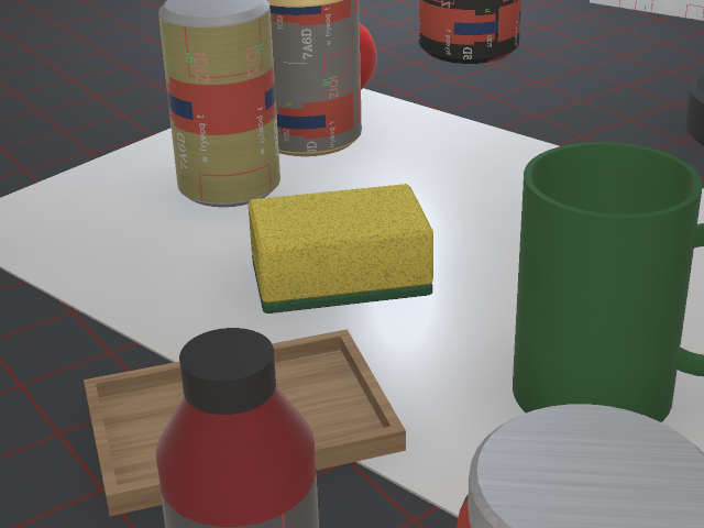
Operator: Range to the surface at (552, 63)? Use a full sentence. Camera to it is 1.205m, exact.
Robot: Seen from the camera, the surface at (552, 63) lies at a depth of 1.205m.
